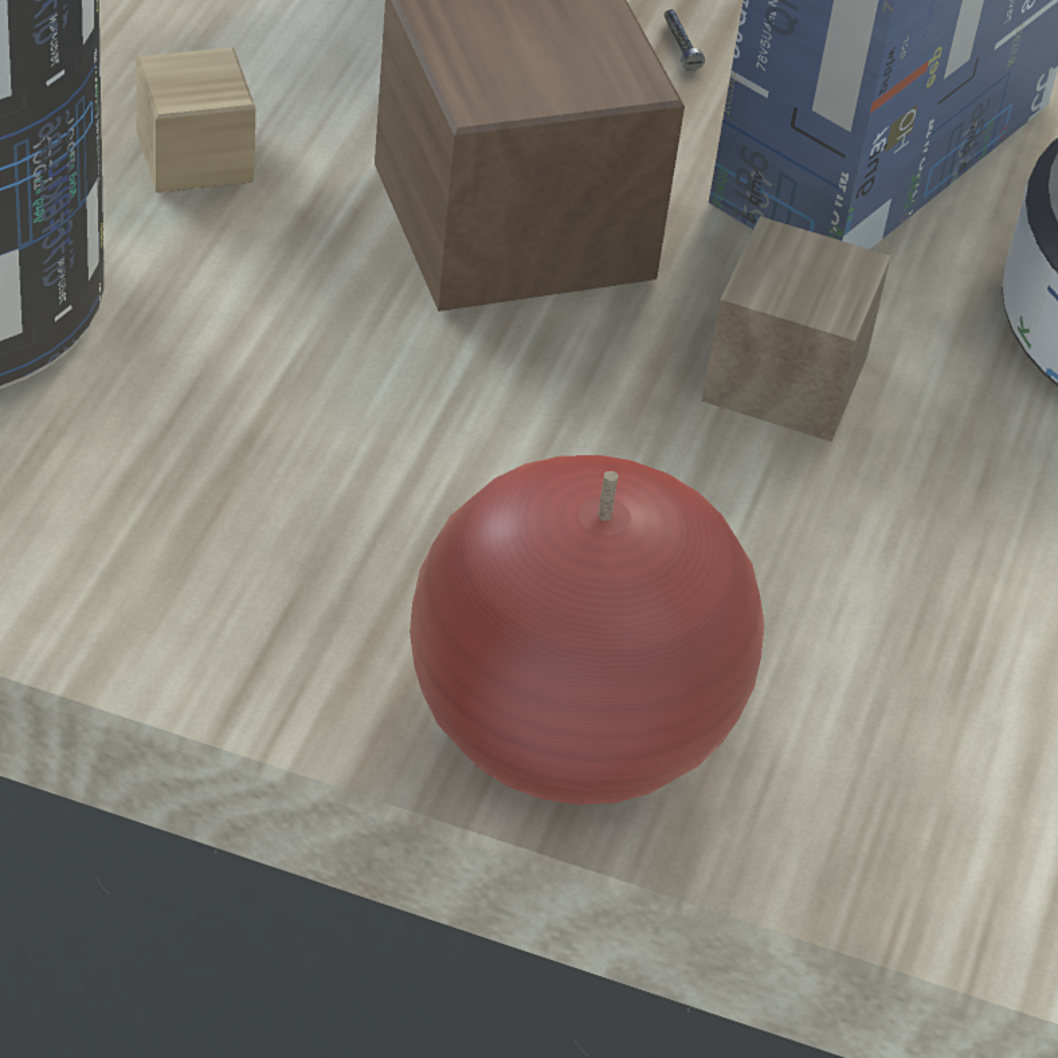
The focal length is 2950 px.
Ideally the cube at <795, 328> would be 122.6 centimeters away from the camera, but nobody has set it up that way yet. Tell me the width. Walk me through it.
Distance: about 62.0 cm
Edge pixels: (719, 306), (867, 350)
Size in the image = sqrt((867 - 719)^2 + (350 - 306)^2) = 154 px
True size = distance * size in the image / focal length = 62.0 * 154 / 2950 = 3.2 cm
